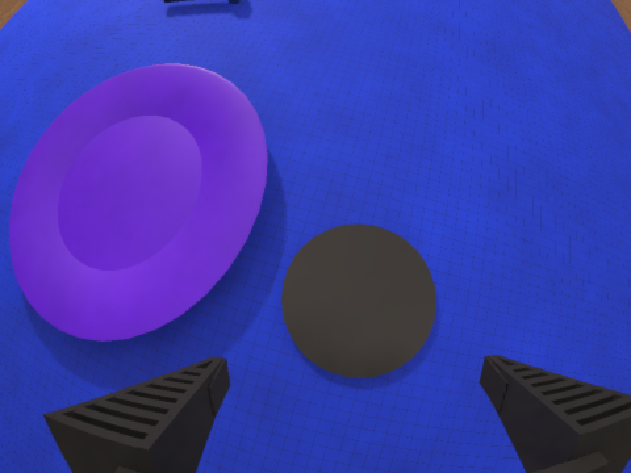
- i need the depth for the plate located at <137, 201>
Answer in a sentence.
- The depth is 220 mm.
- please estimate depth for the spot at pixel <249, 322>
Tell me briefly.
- About 201 mm.
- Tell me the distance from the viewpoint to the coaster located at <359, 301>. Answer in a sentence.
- That's 202 mm.
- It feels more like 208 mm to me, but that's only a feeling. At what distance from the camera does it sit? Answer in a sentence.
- It's about 202 mm away.
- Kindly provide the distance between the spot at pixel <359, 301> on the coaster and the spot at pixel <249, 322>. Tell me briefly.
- Around 69 mm, point to point.
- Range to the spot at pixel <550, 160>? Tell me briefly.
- Somewhere near 249 mm.
